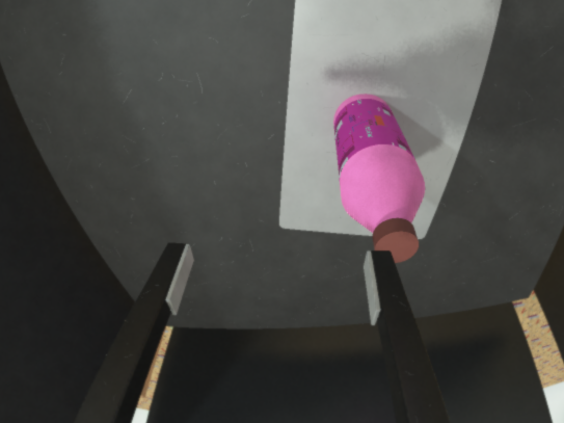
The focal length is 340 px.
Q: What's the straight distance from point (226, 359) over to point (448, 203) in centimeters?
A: 57 centimeters
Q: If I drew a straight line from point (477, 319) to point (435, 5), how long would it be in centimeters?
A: 66 centimeters
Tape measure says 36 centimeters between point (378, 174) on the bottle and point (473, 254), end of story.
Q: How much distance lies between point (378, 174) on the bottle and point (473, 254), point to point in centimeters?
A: 36 centimeters
